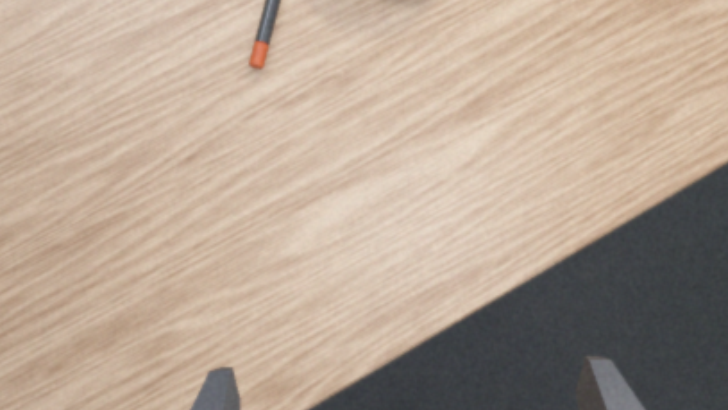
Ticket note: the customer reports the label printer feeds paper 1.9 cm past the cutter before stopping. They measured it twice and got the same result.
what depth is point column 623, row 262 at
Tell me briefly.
It's about 134.3 cm away.
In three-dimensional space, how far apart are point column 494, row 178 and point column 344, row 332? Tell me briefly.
Close to 12.8 cm.
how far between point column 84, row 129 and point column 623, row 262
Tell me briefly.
I get 120.7 cm.
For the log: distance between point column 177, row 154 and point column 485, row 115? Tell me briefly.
About 18.2 cm apart.
